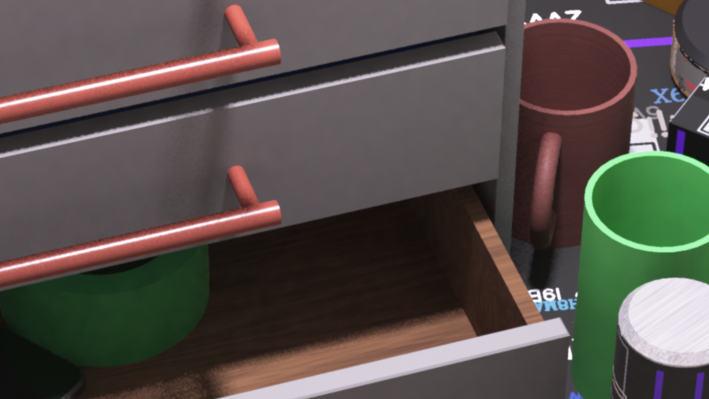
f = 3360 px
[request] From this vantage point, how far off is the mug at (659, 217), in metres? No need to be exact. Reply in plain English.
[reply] Estimated at 1.6 meters.
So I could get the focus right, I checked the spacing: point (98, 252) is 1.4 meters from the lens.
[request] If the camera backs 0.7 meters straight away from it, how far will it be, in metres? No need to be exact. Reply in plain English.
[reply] It works out to 2.1 meters.
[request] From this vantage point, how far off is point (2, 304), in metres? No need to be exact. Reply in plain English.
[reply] Depth: 1.5 meters.
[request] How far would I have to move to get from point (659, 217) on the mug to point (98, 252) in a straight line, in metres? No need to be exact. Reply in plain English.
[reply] I get 0.3 meters.
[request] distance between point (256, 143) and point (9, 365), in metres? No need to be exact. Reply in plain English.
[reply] I get 0.2 meters.
